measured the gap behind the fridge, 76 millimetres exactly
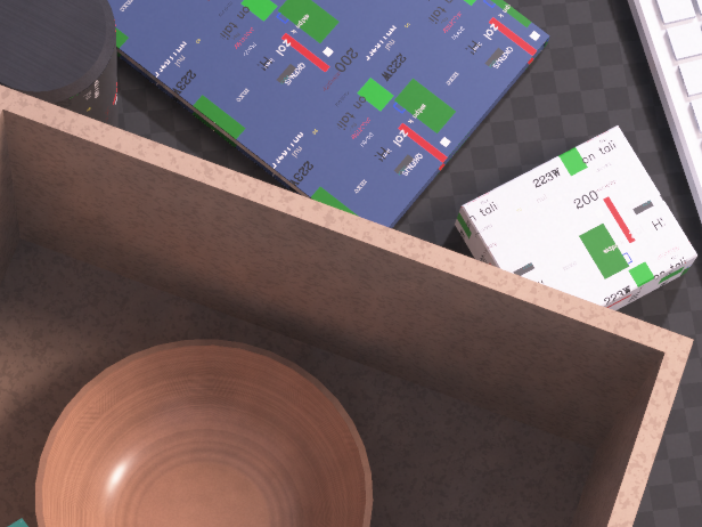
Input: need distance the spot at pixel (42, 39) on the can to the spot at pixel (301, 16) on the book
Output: 171 millimetres.
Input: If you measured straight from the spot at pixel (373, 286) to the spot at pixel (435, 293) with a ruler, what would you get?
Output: 33 millimetres.
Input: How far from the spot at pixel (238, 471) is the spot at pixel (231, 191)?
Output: 179 millimetres.
